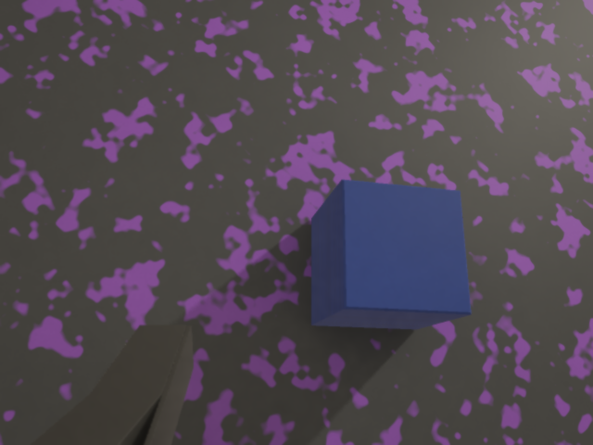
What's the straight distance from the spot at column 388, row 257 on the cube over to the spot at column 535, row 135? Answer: 9.3 centimetres.
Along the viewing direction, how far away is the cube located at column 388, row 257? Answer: 12.3 centimetres.
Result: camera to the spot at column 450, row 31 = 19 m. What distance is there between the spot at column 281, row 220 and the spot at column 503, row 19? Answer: 11.7 centimetres.
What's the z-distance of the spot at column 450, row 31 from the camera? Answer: It looks closer to 18.9 centimetres, so I'd double-check that 19 m.
